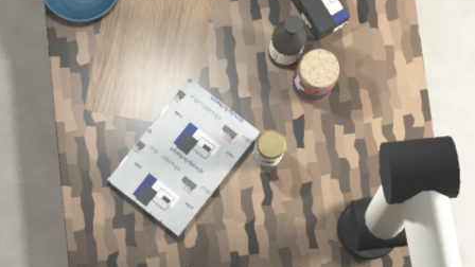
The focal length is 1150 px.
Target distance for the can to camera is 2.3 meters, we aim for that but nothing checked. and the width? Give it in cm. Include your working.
Distance from the camera ≈ 200.8 cm
Edge pixels: (255, 142), (282, 155)
Apparent size = sqrt((282 - 255)^2 + (155 - 142)^2) = 30 px
Actual size = distance from the camera * apparent size / focal length = 200.8 * 30 / 1150 = 5.2 cm
